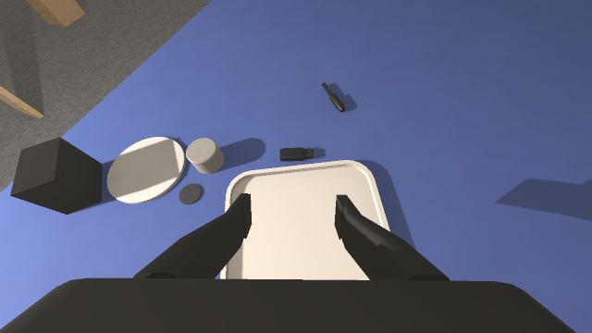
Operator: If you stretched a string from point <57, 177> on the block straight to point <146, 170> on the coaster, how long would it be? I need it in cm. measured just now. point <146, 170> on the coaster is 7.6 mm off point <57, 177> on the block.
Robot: It looks closer to 7.6 centimetres, so I'd double-check that 7.6 mm.
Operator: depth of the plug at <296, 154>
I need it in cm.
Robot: 27.2 centimetres
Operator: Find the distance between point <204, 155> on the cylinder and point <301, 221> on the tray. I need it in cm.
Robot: 13.1 centimetres
